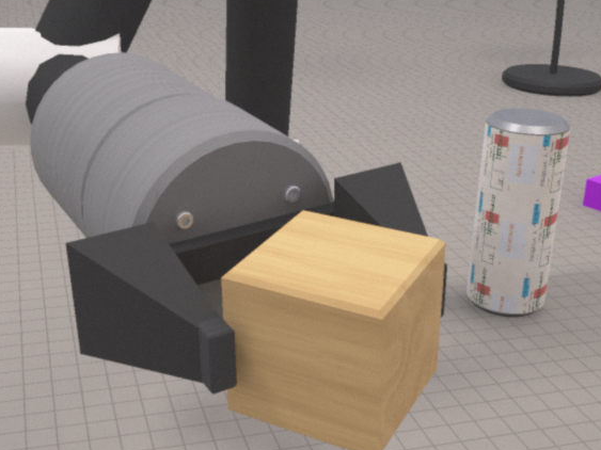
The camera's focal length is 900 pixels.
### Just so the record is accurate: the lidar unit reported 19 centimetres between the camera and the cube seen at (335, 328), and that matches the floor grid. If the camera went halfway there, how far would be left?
9.5 centimetres

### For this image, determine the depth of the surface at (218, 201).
About 24.4 centimetres

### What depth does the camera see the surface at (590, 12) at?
About 194.2 centimetres

